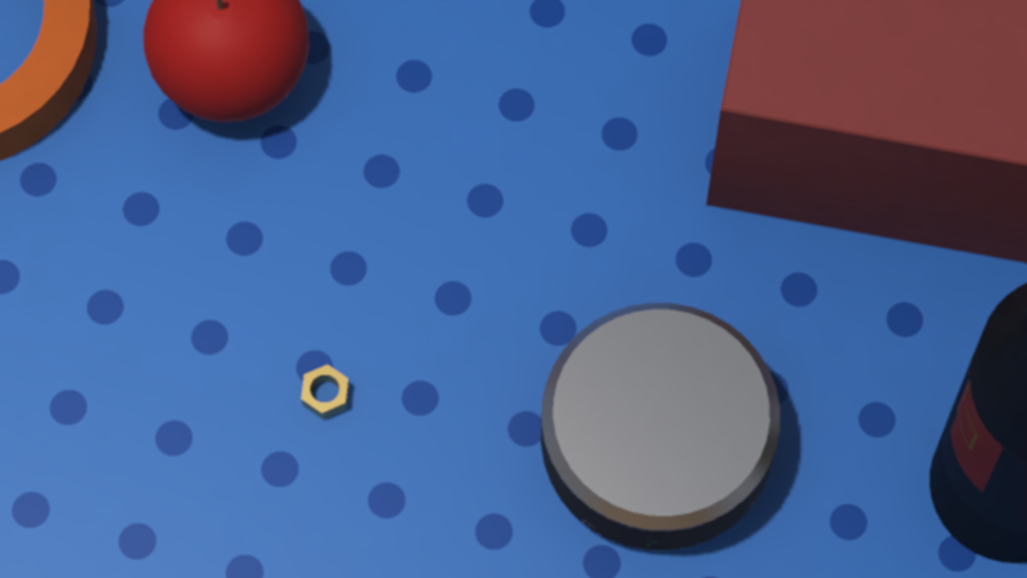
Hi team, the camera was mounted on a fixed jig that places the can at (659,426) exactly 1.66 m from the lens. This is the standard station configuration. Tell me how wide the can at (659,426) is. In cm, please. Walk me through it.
Depth = 166.0 cm (your figure)
Edge pixels: (542, 419), (778, 433)
Apparent span = sqrt((778 - 542)^2 + (433 - 419)^2) = 236 px
Focal length ≈ 3410 px
True span = depth * apparent span / focal length = 166.0 * 236 / 3410 = 11.5 cm
